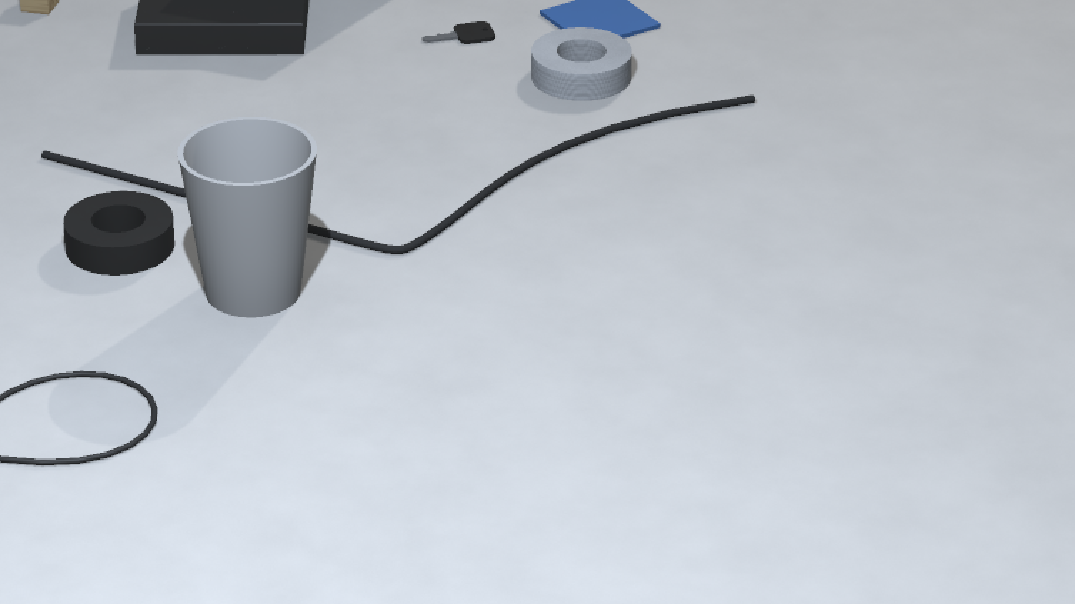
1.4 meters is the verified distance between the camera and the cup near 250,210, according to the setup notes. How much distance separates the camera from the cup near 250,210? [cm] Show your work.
Depth ≈ 140.0 cm, as given
No estimate is needed, so the answer is 140.0 cm.
